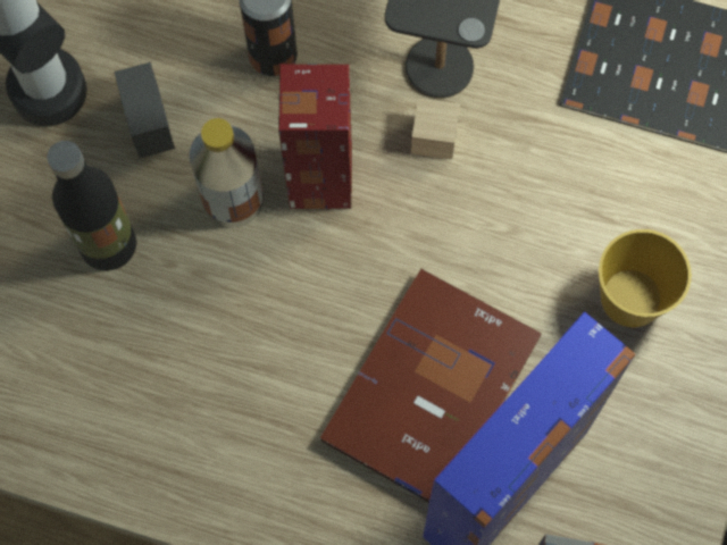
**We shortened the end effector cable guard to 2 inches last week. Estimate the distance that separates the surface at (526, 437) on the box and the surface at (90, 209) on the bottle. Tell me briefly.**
Close to 18.9 inches.

